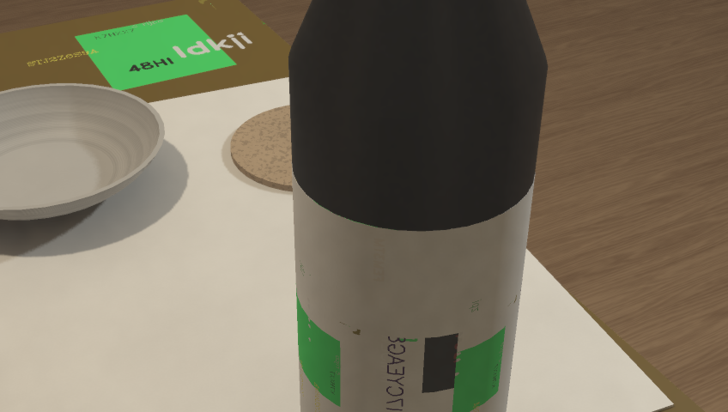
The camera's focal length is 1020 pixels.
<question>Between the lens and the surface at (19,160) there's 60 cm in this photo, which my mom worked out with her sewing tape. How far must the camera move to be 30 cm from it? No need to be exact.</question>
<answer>30 cm</answer>
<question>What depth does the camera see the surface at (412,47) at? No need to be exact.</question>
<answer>approximately 27 cm</answer>
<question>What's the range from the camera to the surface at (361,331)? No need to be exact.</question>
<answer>approximately 32 cm</answer>
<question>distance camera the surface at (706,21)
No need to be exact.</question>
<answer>approximately 248 cm</answer>
